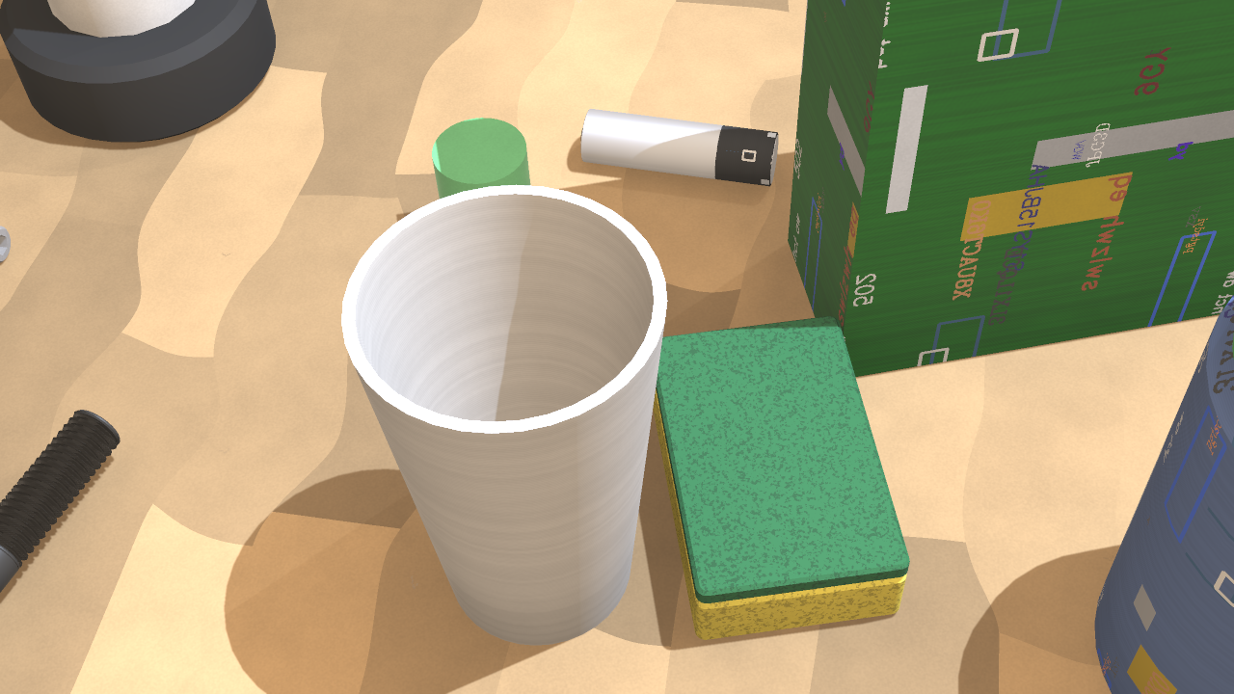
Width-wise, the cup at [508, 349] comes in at 2.7 inches.
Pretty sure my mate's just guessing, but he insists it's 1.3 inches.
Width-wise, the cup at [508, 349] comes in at 2.7 inches.
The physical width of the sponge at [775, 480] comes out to 2.3 inches.
